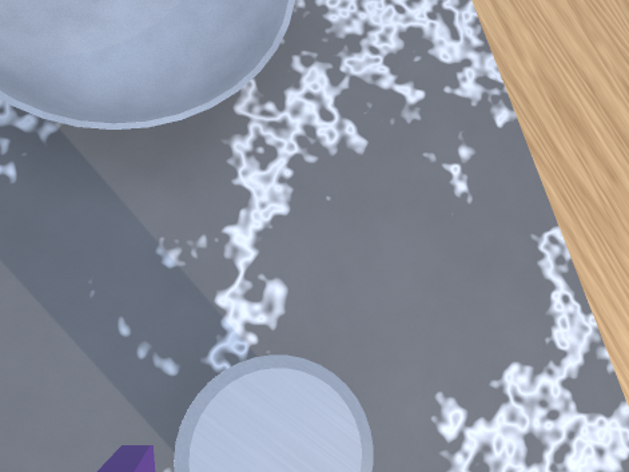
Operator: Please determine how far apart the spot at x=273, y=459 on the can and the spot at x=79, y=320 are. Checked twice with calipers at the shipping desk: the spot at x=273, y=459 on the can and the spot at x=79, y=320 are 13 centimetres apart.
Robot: 13 centimetres
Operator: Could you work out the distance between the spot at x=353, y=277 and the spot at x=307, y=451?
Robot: About 12.5 centimetres
